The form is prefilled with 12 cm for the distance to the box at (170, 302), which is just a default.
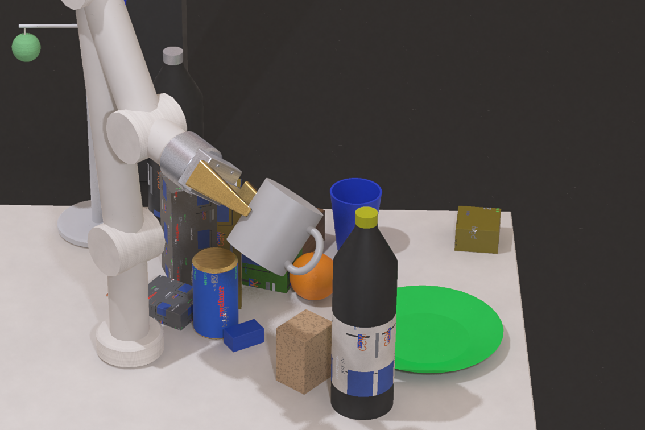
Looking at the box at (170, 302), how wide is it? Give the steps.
Distance from the camera ≈ 349.0 cm
Edge pixels: (148, 303), (192, 302)
Apparent span = sqrt((192 - 148)^2 + (303 - 302)^2) = 44 px
Focal length ≈ 2370 px
True span = distance from the camera * apparent span / focal length = 349.0 * 44 / 2370 = 6.5 cm
